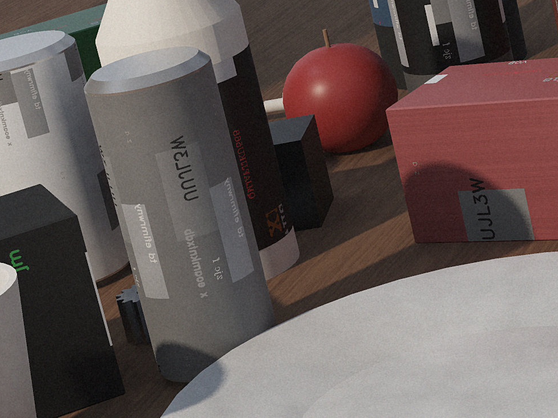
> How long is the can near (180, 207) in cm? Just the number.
12.9
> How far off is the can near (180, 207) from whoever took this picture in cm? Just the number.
81.9
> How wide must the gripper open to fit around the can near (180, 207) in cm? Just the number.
5.2
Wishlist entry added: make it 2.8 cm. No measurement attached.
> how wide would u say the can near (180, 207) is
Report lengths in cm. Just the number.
5.2
